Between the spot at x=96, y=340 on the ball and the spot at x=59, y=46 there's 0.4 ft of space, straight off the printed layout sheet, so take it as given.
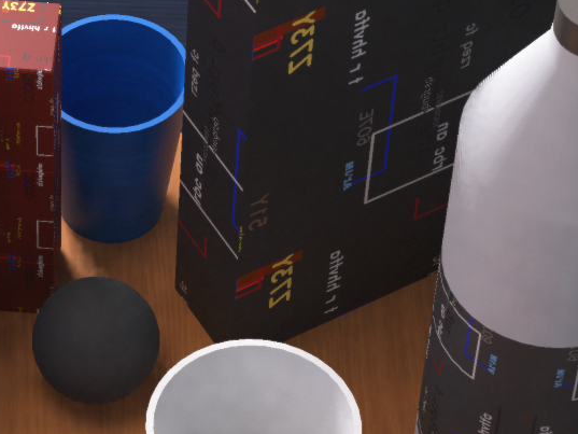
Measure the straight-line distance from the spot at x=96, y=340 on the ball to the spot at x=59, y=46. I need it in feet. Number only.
0.4
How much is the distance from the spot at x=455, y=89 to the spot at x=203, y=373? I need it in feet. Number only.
0.5
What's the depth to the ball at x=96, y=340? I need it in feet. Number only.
4.5
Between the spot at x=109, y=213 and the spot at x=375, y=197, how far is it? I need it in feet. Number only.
0.4
